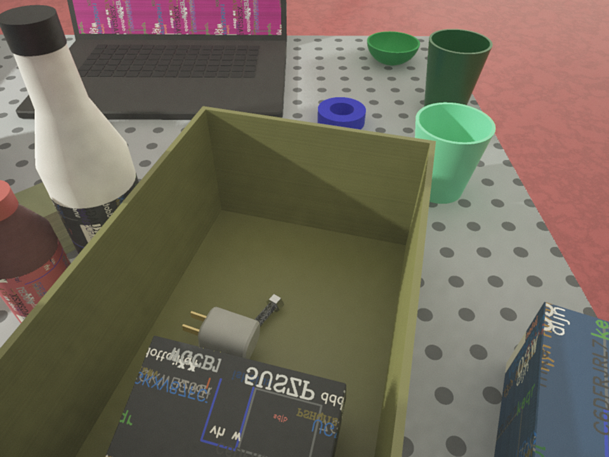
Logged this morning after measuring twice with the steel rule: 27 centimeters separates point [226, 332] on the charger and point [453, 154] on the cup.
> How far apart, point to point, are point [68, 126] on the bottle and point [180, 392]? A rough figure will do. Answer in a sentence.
A straight line from point [68, 126] on the bottle to point [180, 392] would be 17 centimeters long.
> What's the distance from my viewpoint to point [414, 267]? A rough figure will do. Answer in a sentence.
Relative to the camera, point [414, 267] sits at a depth of 27 centimeters.
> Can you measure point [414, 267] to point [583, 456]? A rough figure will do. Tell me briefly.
Going straight from point [414, 267] to point [583, 456] covers 13 centimeters.
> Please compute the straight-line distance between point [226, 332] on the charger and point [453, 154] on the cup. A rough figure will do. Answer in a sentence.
Measured in 3D, the distance from point [226, 332] on the charger to point [453, 154] on the cup is 27 centimeters.
